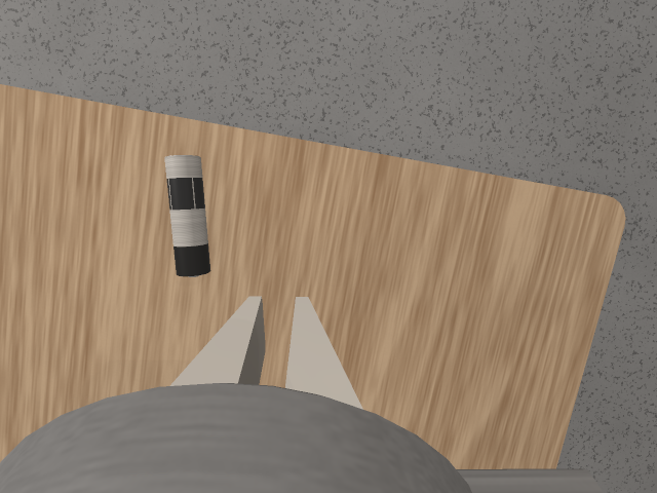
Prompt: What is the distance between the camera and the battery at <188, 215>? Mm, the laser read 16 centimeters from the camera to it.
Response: 16 centimeters.

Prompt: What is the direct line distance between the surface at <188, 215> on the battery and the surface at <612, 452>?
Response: About 24.9 centimeters.

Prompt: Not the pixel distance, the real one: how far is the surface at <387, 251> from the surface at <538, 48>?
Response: About 11.5 centimeters.

